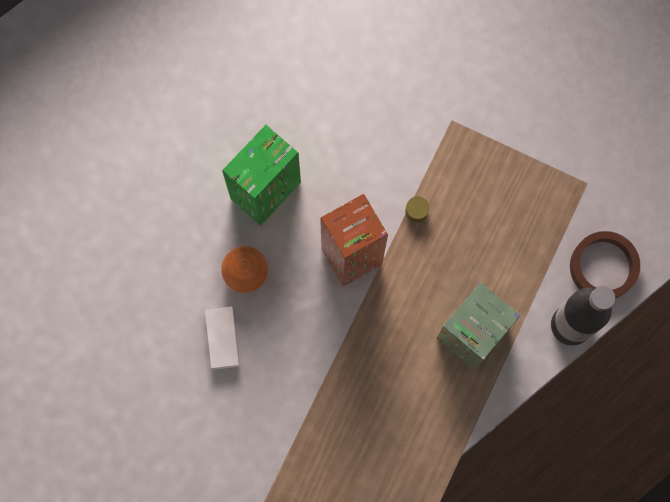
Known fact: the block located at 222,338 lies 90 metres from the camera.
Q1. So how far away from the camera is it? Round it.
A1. I think there's been a mix-up: it looks like 1.9 metres, not 90 metres.

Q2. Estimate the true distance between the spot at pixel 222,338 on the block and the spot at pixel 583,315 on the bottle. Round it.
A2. 0.5 metres

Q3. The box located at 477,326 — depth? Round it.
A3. 1.8 metres

